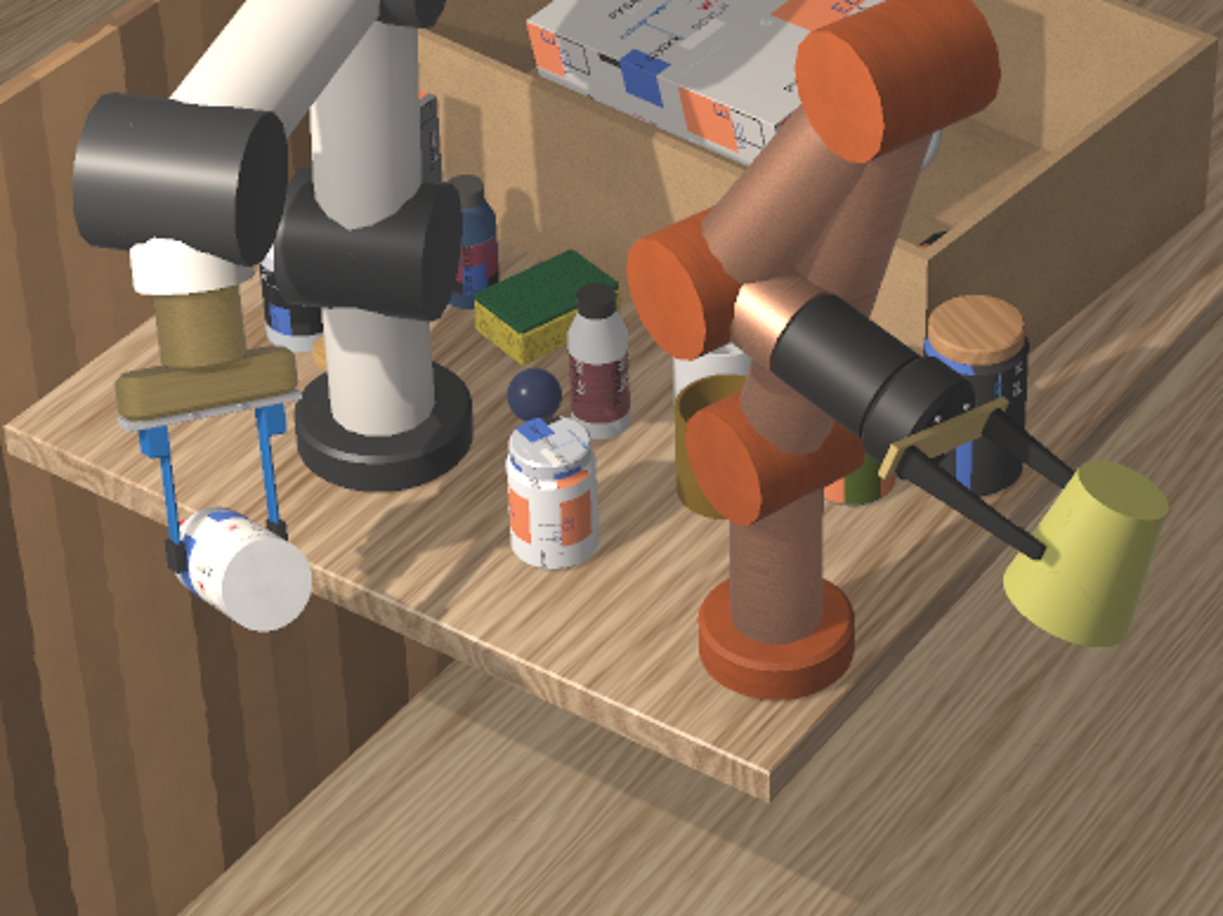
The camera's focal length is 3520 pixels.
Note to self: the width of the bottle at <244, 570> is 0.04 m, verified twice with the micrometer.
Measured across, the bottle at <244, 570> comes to 0.04 m.
